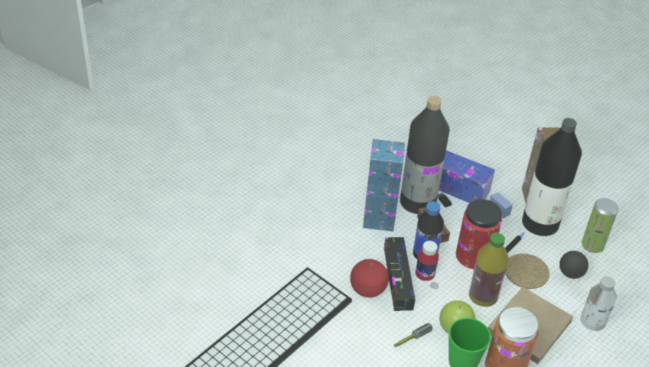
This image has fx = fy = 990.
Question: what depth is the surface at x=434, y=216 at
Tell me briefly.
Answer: 2.14 meters, roughly.

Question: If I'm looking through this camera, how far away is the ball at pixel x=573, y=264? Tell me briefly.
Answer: 2.17 meters, roughly.

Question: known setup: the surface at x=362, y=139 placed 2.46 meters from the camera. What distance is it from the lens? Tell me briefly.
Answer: 2.46 meters, going by the figure you gave.

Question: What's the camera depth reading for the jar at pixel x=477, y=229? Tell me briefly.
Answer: That's 2.08 meters.

